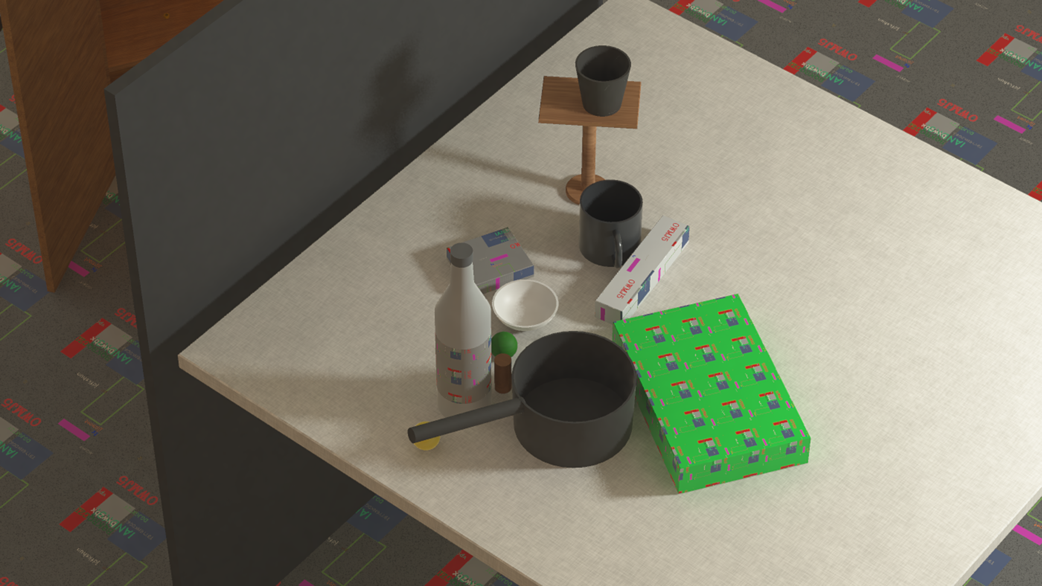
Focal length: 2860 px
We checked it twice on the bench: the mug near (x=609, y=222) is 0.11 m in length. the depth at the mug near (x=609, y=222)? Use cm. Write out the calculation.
Physical size ≈ 11.0 cm (your figure)
Endpoints: (608, 266), (612, 179)
Size in pixels = √((612 − 608)² + (266 − 179)²) = 87 px
Depth = focal length × physical size ÷ size in pixels = 2860 × 11.0 ÷ 87 = 361.6 cm
